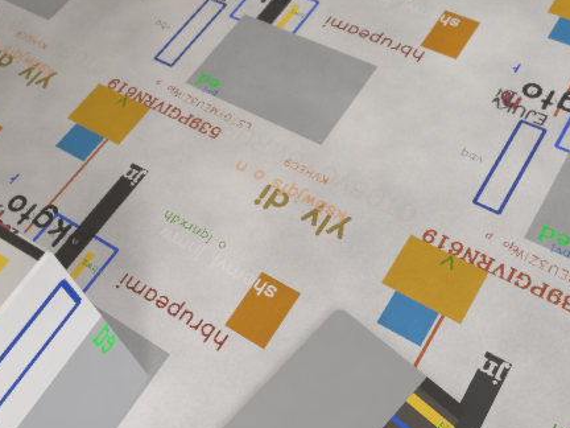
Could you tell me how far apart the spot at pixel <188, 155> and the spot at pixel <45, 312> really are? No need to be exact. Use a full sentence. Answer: In the real scene, the spot at pixel <188, 155> and the spot at pixel <45, 312> are separated by 5 in, point to point.
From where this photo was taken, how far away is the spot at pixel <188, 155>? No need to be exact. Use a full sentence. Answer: Relative to the camera, the spot at pixel <188, 155> sits at a depth of 10 in.
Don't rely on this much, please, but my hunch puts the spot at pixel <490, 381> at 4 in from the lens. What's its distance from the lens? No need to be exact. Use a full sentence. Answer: The spot at pixel <490, 381> has a depth from the camera of 8 in.
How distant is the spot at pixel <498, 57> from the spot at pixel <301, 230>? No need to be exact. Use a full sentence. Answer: A straight line from the spot at pixel <301, 230> to the spot at pixel <498, 57> would be 5 in long.
